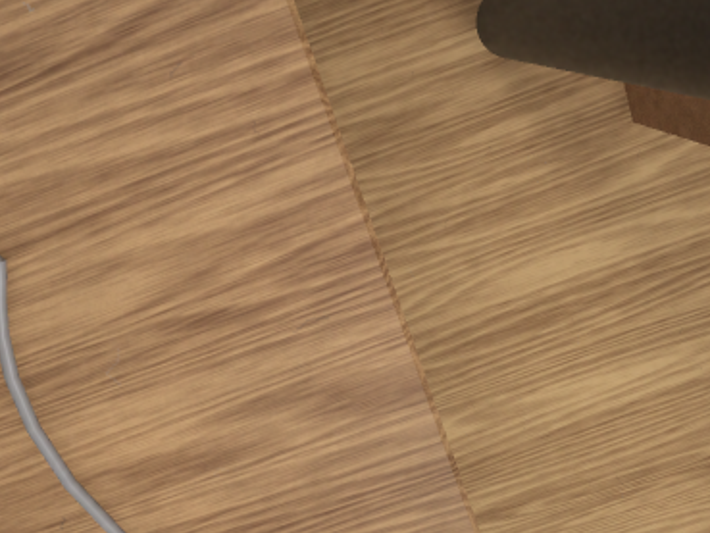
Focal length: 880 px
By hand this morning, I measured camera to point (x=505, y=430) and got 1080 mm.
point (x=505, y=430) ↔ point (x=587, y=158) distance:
337 mm
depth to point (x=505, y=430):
1080 mm
